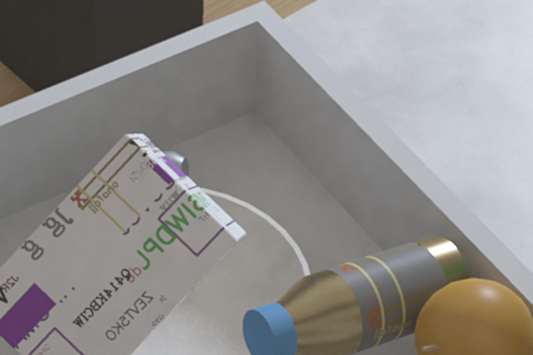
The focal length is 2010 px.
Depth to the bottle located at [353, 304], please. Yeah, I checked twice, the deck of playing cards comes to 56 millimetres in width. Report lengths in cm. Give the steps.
Real size: about 4.4 cm
Endpoints: (342, 264), (370, 347)
Size in pixels = sqrt((370 - 342)^2 + (347 - 264)^2) = 88 px
Distance = focal length * real size / size in pixels = 2010 * 4.4 / 88 = 100.5 cm
